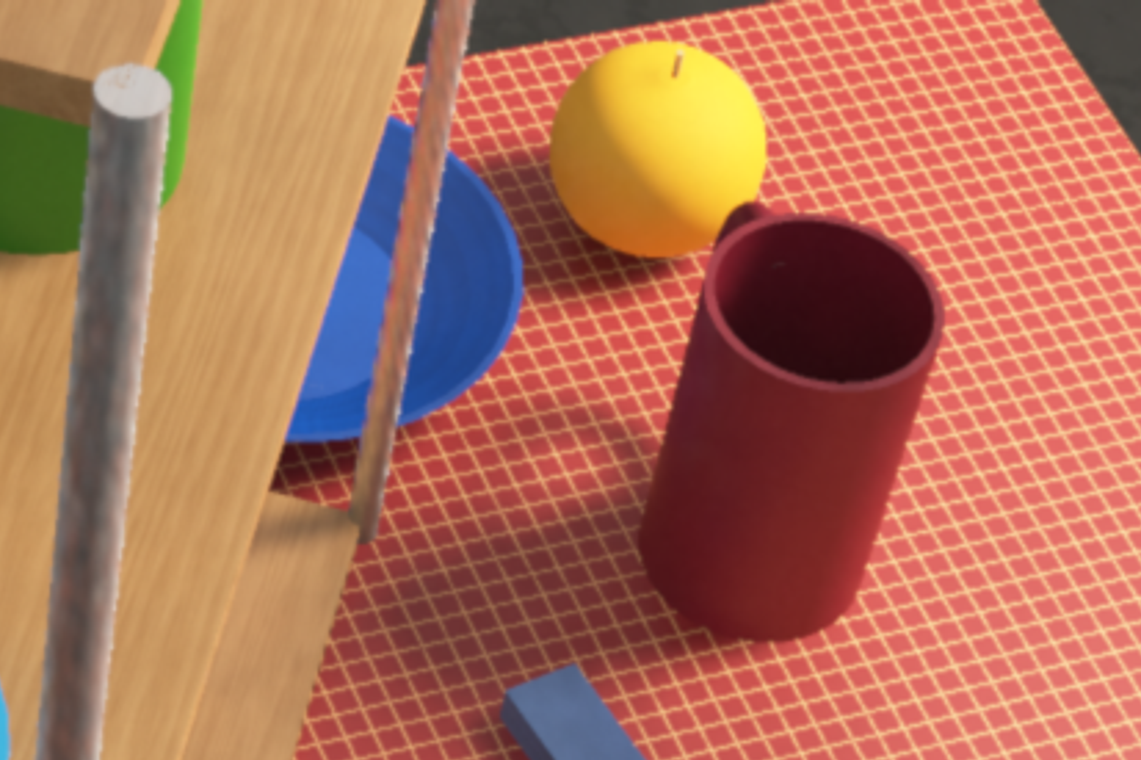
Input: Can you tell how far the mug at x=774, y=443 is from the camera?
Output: 46 in
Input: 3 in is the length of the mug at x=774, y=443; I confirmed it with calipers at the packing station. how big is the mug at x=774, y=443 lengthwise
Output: 3 in
